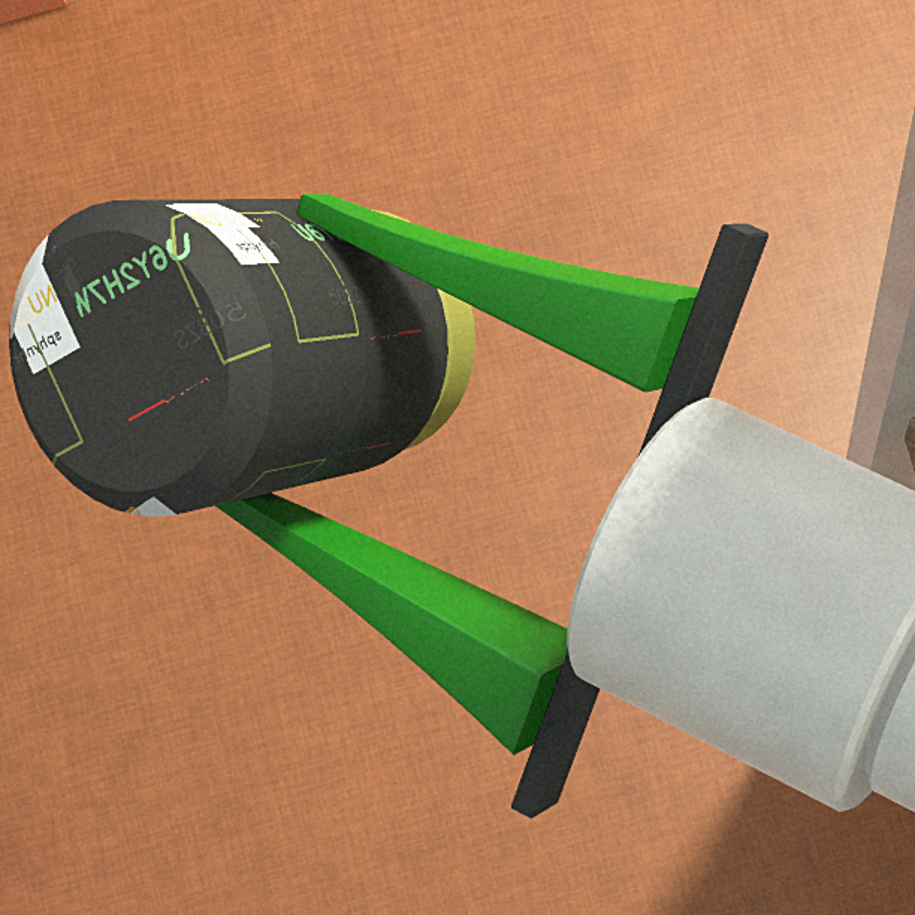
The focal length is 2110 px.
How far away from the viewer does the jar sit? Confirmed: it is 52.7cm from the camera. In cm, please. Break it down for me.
Distance from the camera ≈ 52.7 cm (given)
So the depth is 52.7 cm.
